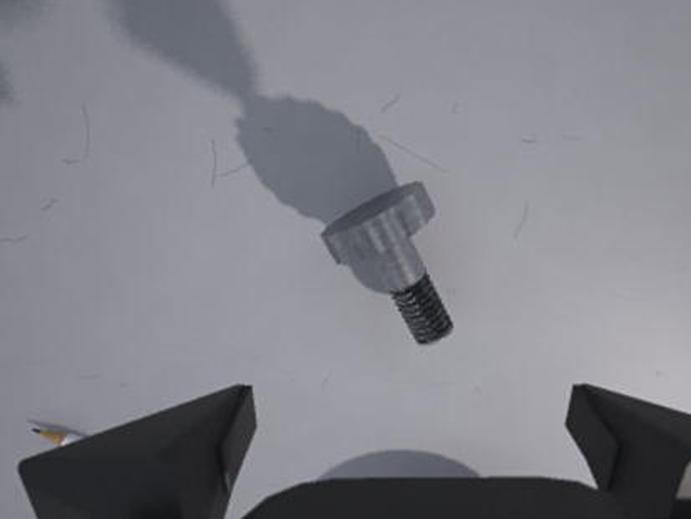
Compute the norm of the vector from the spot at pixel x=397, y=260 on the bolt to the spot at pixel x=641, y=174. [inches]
A straight line from the spot at pixel x=397, y=260 on the bolt to the spot at pixel x=641, y=174 would be 4.8 inches long.
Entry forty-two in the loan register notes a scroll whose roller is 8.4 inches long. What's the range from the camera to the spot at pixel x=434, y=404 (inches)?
The distance from the camera to the spot at pixel x=434, y=404 is 9.3 inches.
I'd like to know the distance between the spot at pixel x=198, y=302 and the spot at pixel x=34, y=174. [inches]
The straight-line distance between the spot at pixel x=198, y=302 and the spot at pixel x=34, y=174 is 3.6 inches.
